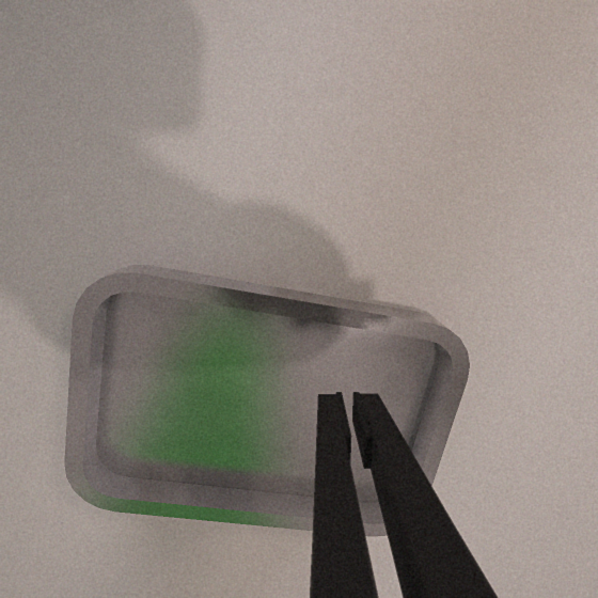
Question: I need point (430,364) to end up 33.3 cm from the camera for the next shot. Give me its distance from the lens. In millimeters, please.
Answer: 190 mm

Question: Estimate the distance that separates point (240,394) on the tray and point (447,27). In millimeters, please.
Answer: 178 mm

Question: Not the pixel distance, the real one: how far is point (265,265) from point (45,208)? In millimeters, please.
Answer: 93 mm

